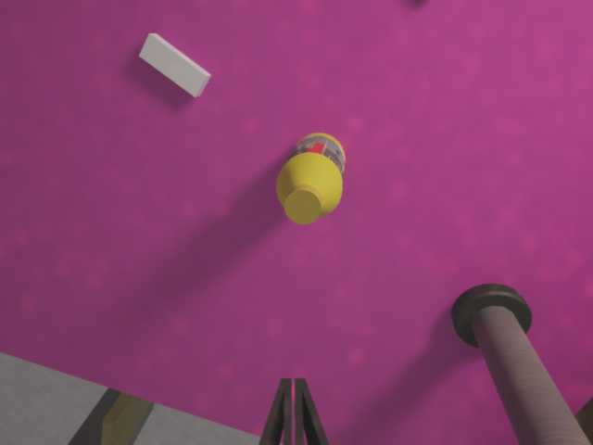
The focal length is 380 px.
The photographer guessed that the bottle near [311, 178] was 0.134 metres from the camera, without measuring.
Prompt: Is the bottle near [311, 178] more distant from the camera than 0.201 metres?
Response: yes

